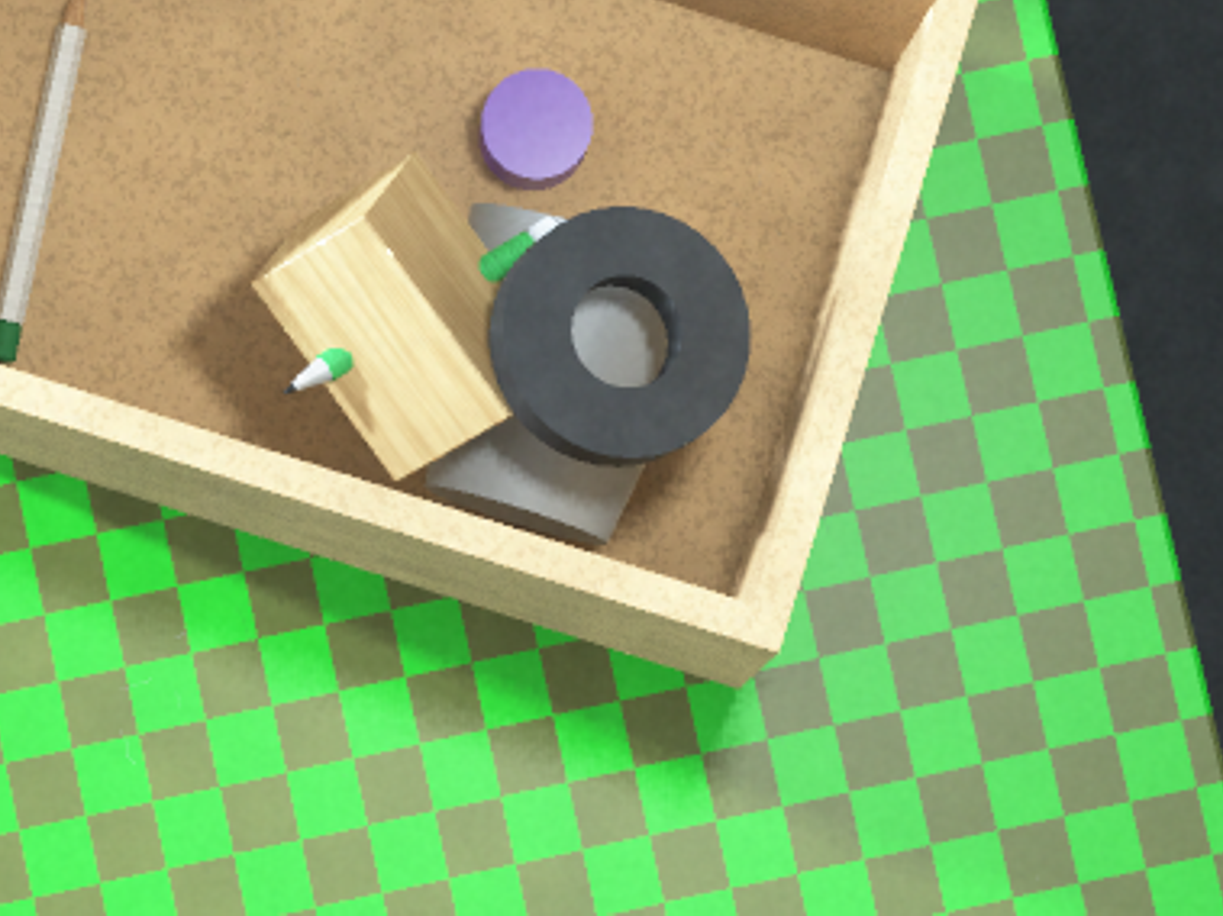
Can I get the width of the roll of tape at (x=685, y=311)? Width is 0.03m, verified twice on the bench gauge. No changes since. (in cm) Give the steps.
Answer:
Real size ≈ 3.0 cm (as stated)
Answer: 3.0 cm
